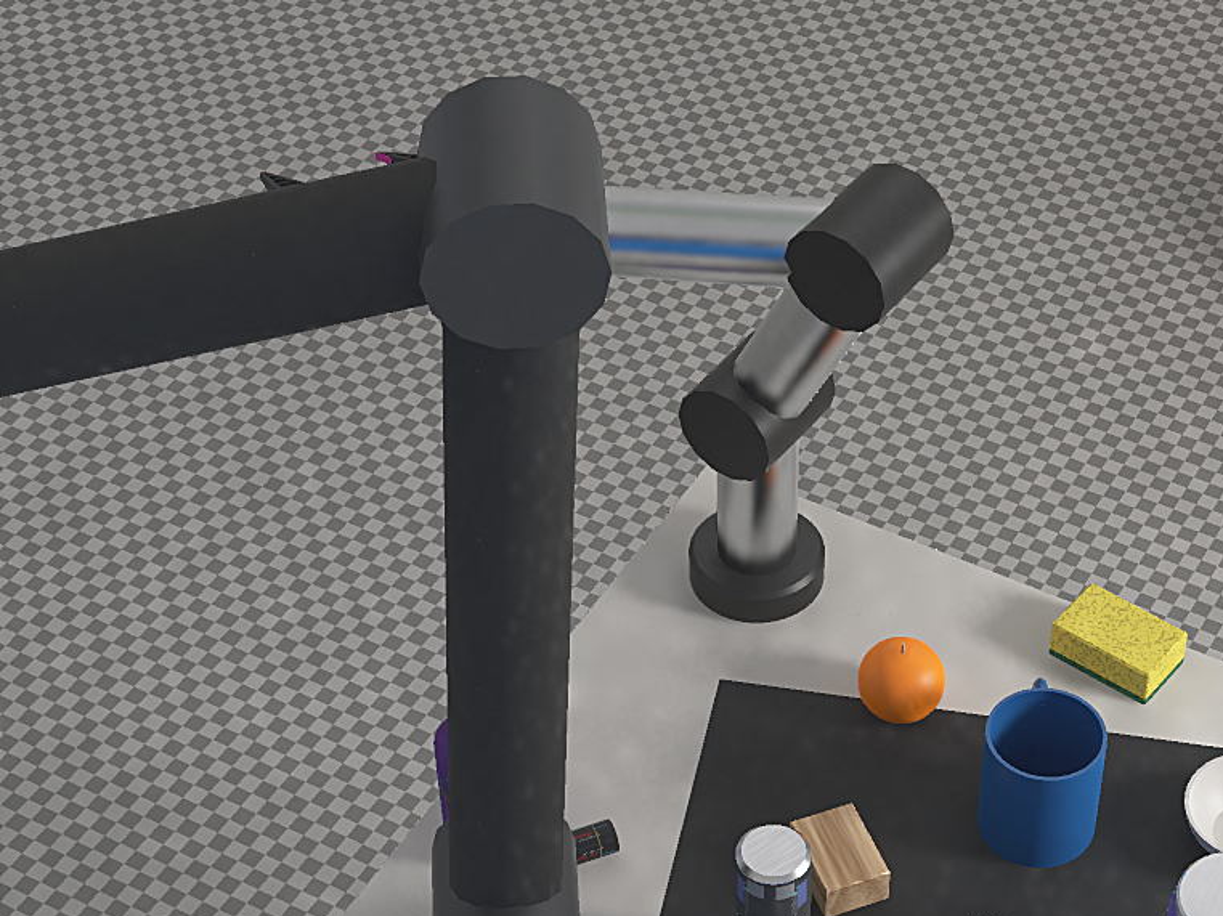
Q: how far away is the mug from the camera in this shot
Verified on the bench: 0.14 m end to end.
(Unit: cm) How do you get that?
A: Real size = 14.0 cm (your figure)
Endpoints: (1028, 865), (1052, 688)
Apparent size = √((1052 − 1028)² + (865 − 688)²) = 179 px
Focal length ≈ 2870 px
Distance from the camera = focal length × real size / apparent size = 2870 × 14.0 / 179 = 224.5 cm
